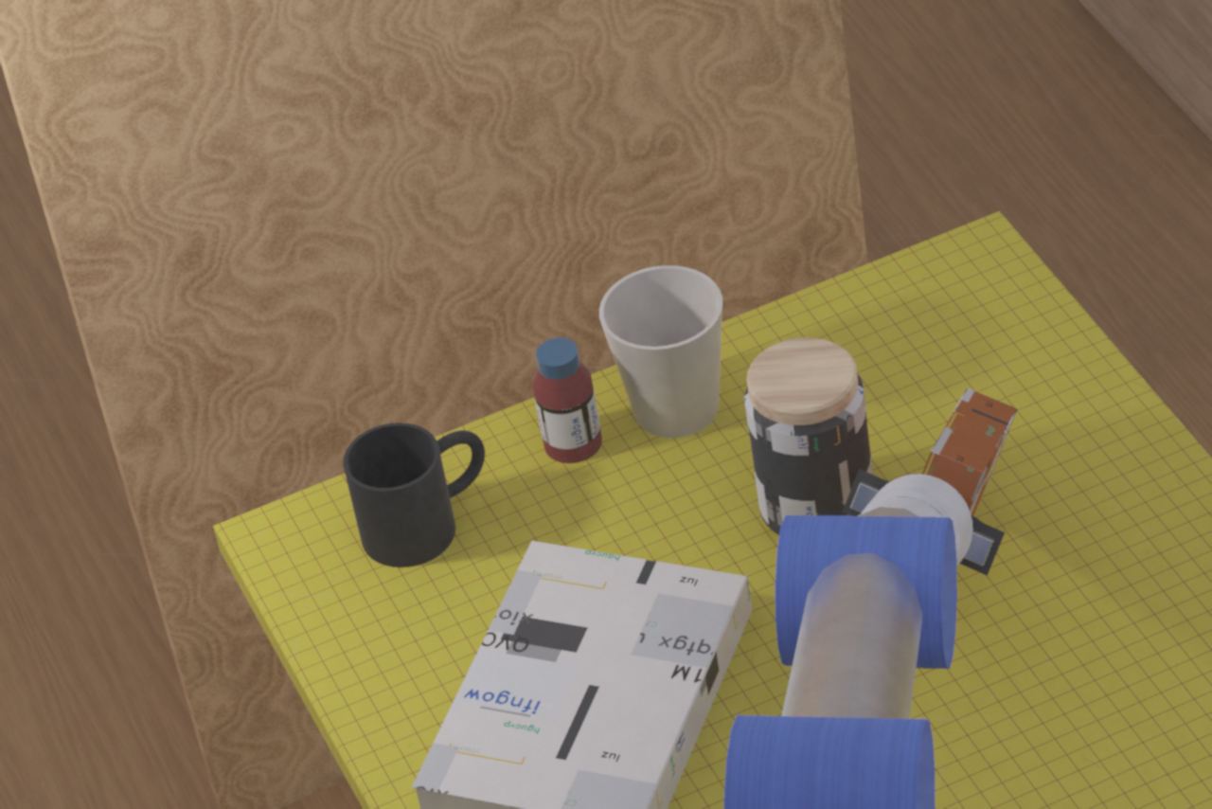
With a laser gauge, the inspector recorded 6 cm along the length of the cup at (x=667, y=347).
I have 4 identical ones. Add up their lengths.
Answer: It works out to 24 cm.
